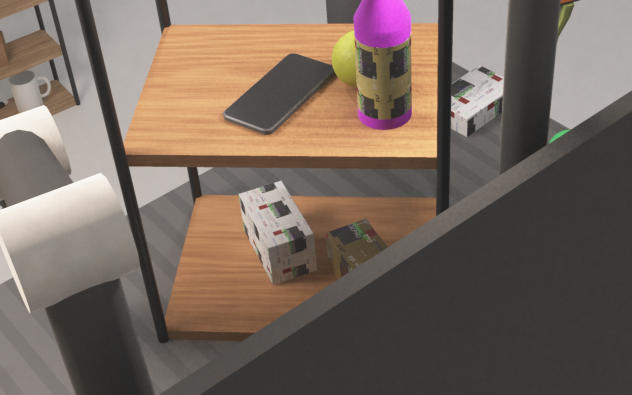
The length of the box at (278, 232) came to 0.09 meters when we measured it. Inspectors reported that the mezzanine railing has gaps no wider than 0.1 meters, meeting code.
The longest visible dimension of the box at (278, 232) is 0.09 meters.
